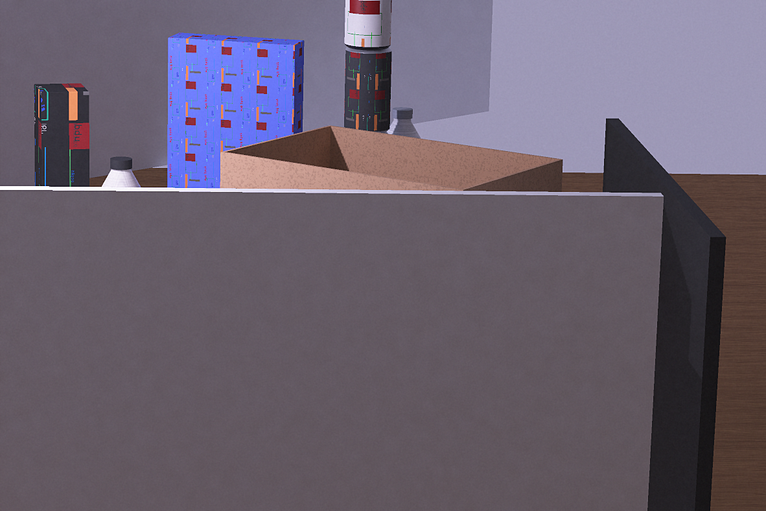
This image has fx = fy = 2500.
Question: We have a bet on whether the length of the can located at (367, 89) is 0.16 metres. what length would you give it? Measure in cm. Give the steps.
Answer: Depth: about 355.3 cm
Endpoints: (366, 130), (368, 49)
Apparent size = sqrt((368 - 366)^2 + (130 - 49)^2) = 81 px
Physical size = depth * apparent size / focal length = 355.3 * 81 / 2500 = 11.5 cm
